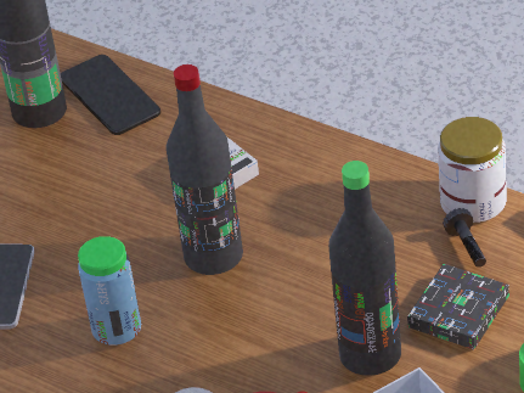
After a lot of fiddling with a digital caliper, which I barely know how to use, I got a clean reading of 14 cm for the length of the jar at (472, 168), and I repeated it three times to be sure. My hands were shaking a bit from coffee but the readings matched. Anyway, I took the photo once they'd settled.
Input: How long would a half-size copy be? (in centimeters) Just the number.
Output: 7
